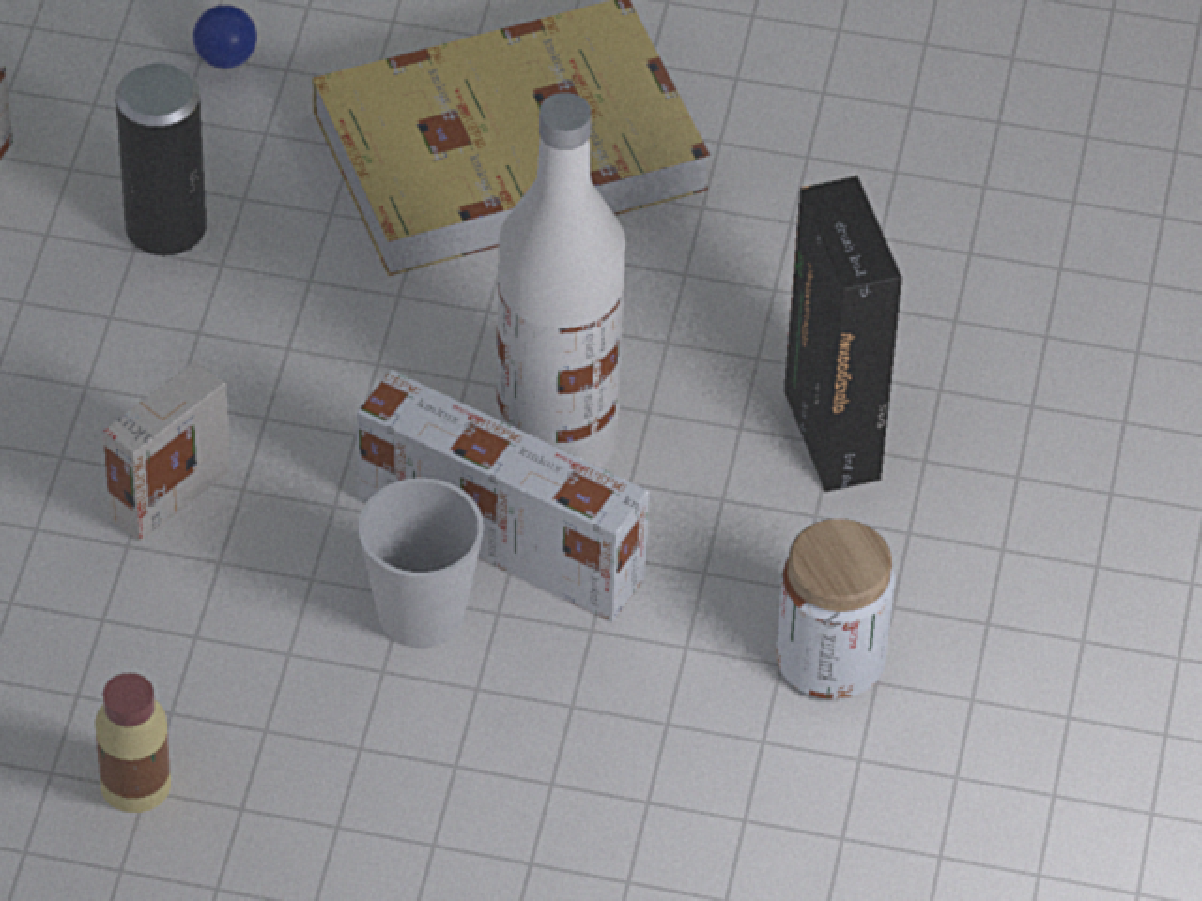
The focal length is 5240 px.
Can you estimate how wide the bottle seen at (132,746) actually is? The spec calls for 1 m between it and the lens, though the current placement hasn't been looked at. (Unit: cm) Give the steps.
Distance: about 306.1 cm
Edge pixels: (96, 745), (167, 739)
Apparent size = sqrt((167 - 96)^2 + (745 - 739)^2) = 71 px
Actual size = distance * apparent size / focal length = 306.1 * 71 / 5240 = 4.1 cm
